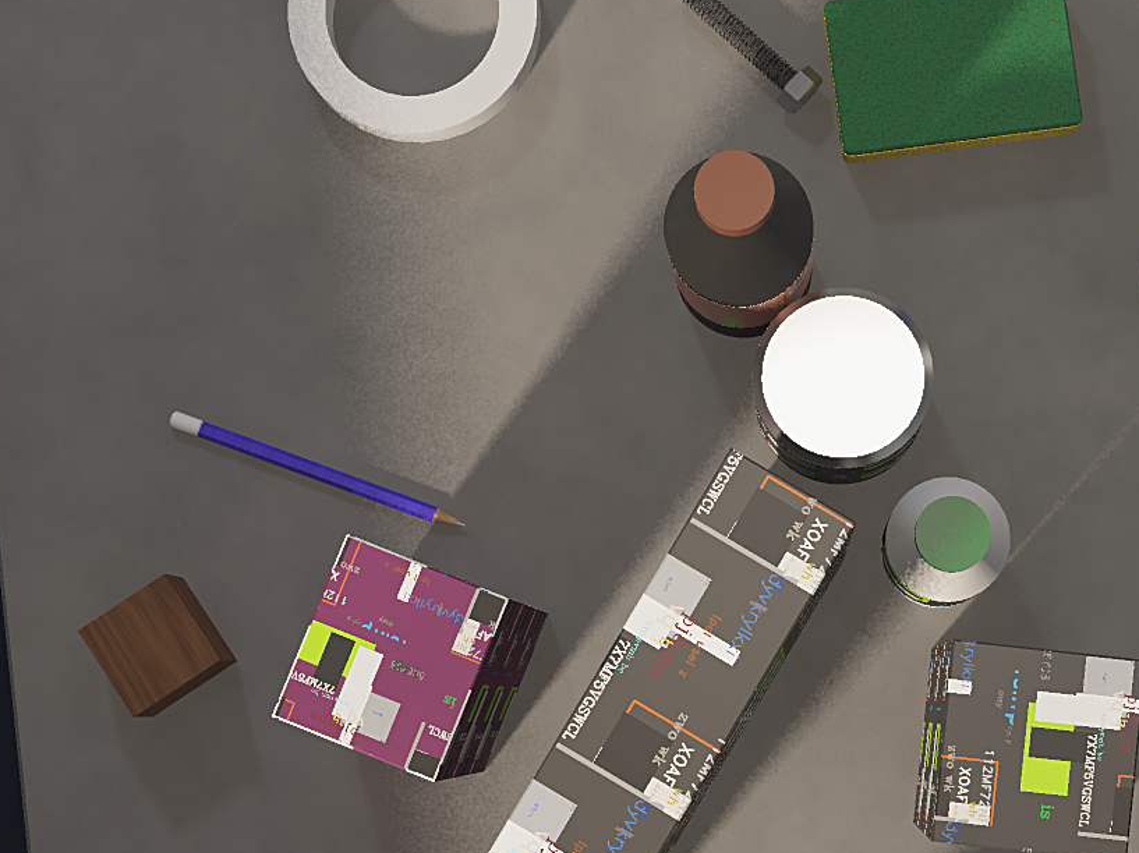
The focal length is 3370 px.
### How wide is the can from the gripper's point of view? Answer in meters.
0.07 m

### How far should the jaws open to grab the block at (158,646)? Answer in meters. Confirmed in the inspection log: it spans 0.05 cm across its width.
Roughly 0.05 m. The 0.05 cm figure must have the wrong number or unit.

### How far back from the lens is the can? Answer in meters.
1.37 m

